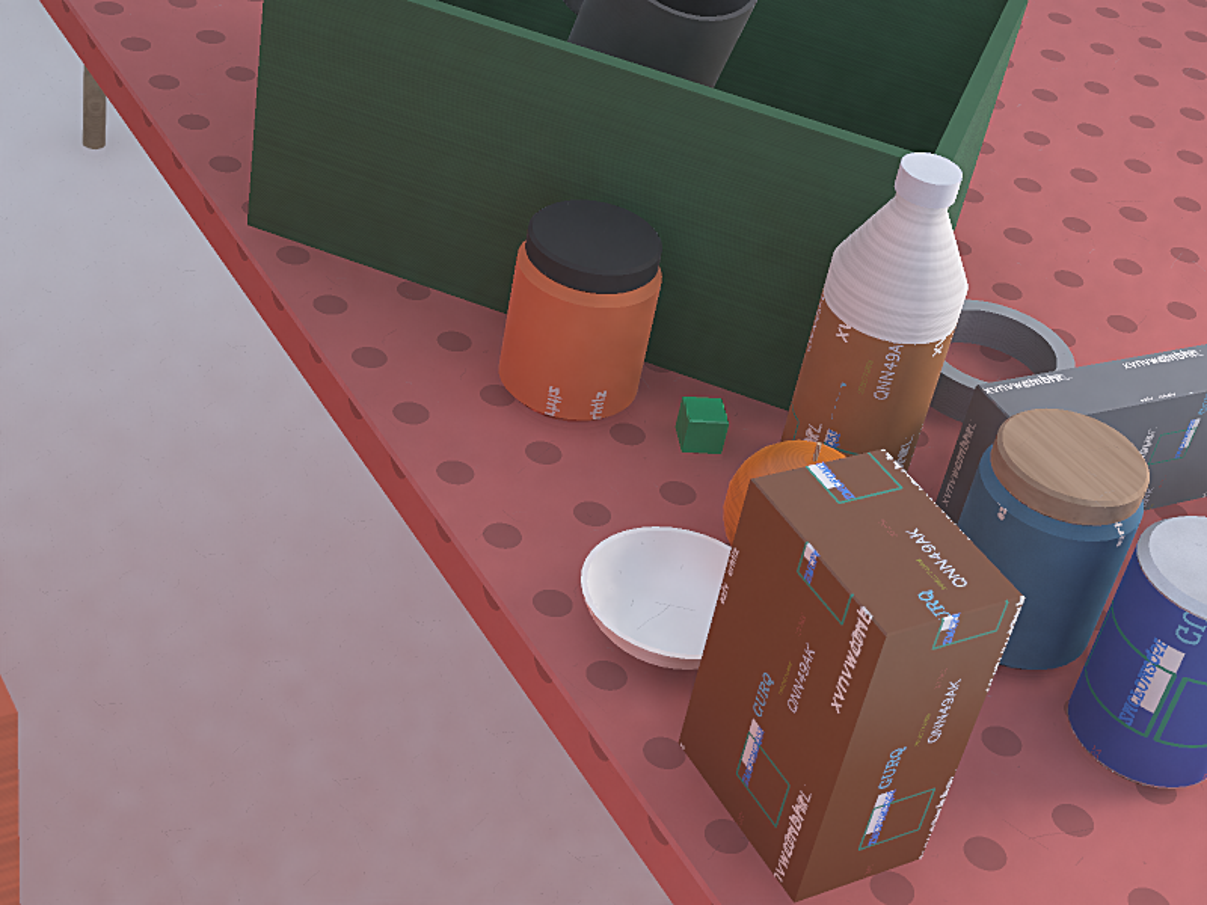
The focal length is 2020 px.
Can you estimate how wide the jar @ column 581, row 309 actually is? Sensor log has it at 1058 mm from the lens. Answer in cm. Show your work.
Depth = 105.8 cm (given)
Opposite edges: (510, 296), (651, 325)
Apparent size = sqrt((651 - 510)**2 + (325 - 296)**2) = 144 px
Actual size = depth * apparent size / focal length = 105.8 * 144 / 2020 = 7.5 cm
